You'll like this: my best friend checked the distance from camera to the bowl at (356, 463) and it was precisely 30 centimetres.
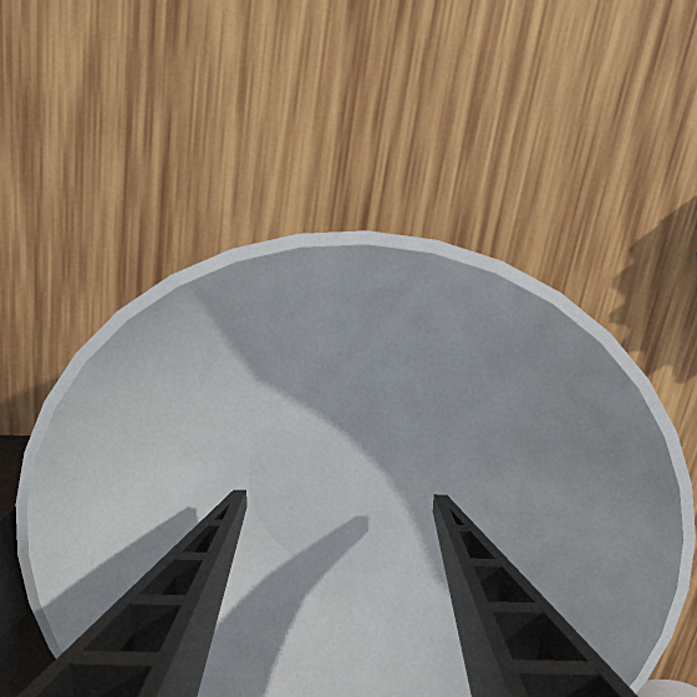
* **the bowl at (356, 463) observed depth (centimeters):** 30
